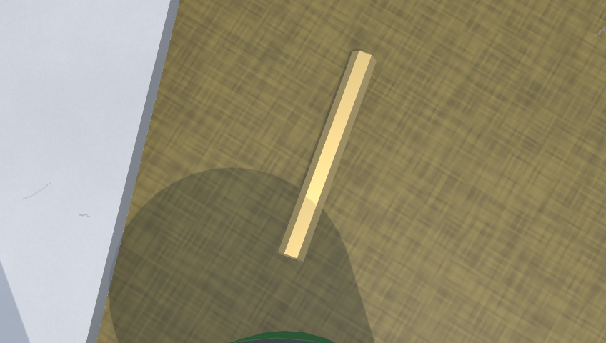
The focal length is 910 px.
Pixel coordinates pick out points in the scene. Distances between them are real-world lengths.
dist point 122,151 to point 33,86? 32 mm
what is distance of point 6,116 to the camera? 254 mm
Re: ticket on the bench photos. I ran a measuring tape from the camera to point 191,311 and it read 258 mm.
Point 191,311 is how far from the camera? 258 mm
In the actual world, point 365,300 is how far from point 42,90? 109 mm
